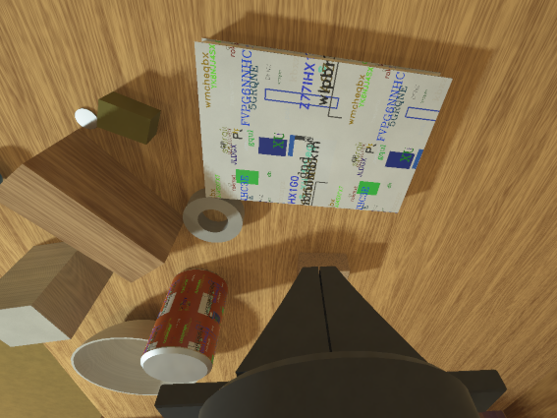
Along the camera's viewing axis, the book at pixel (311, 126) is 0.24 m out.
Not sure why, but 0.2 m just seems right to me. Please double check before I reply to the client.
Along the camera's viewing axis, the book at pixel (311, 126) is 0.24 m out.
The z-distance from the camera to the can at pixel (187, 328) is 0.32 m.
